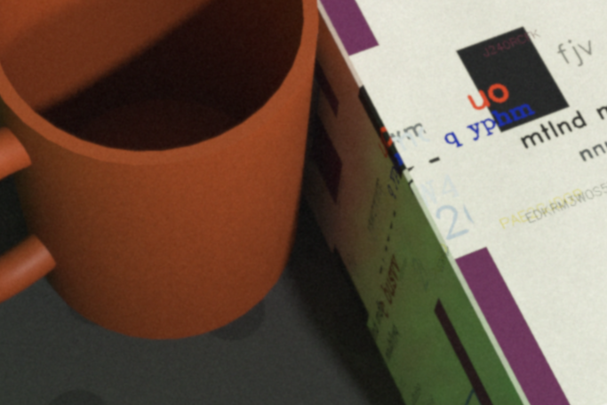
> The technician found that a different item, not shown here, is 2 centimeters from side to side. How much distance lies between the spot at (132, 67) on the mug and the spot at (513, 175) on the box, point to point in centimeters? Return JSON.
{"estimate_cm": 12.1}
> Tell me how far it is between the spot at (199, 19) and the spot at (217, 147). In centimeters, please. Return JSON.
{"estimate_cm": 7.9}
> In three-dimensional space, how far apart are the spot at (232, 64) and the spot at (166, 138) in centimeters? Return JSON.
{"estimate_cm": 3.3}
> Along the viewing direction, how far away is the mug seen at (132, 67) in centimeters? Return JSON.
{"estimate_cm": 39.7}
